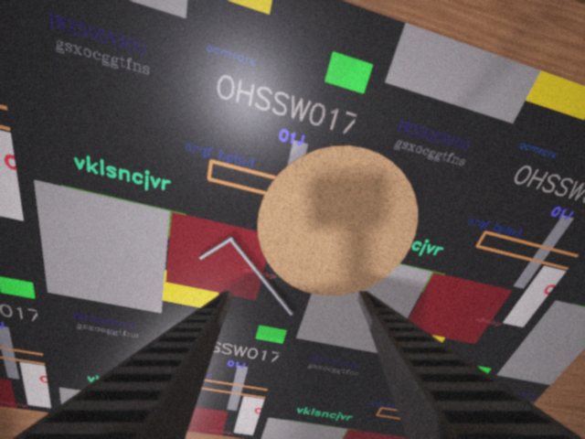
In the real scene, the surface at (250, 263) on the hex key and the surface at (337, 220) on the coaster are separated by 0.065 m, point to point.
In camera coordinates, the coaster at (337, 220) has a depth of 0.139 m.
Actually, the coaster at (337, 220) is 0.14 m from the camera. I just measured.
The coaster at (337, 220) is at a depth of 0.14 m.
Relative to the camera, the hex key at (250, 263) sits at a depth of 0.151 m.
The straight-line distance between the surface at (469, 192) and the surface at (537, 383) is 0.211 m.
